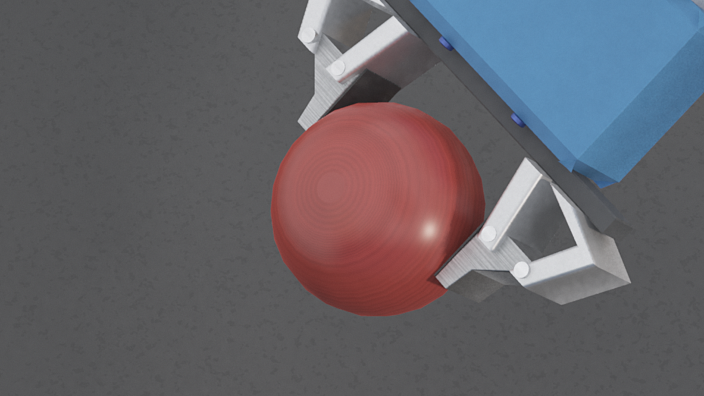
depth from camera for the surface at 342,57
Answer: That's 92.6 centimeters.
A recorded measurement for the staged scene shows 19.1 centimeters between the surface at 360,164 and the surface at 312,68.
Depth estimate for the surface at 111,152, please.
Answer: That's 105.9 centimeters.
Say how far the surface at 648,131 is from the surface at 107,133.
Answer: Straight line: 23.5 centimeters.
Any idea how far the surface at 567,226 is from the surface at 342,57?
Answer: It comes to 14.5 centimeters.
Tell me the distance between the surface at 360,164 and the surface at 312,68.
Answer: Straight line: 19.1 centimeters.
